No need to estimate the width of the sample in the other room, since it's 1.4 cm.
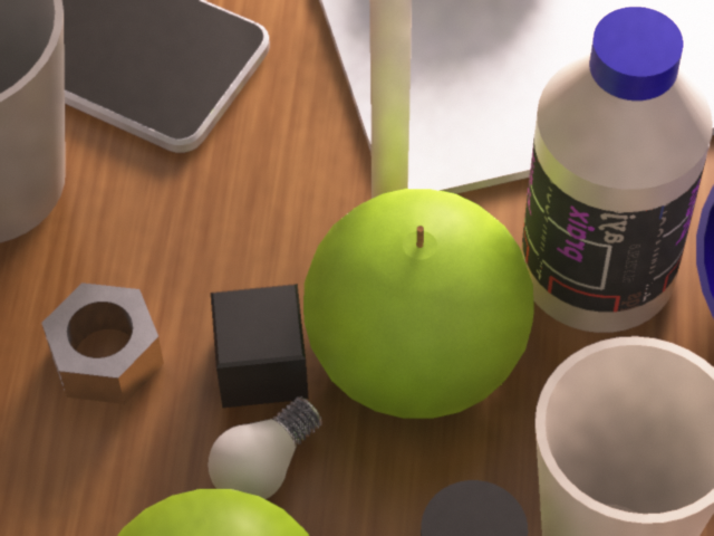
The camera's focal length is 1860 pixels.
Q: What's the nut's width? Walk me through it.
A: Depth: about 68.7 cm
Edges: (53, 361), (153, 324)
Span in pixels = sqrt((153 - 53)^2 + (361 - 324)^2) = 107 px
Actual span = depth * span in pixels / focal length = 68.7 * 107 / 1860 = 4.0 cm
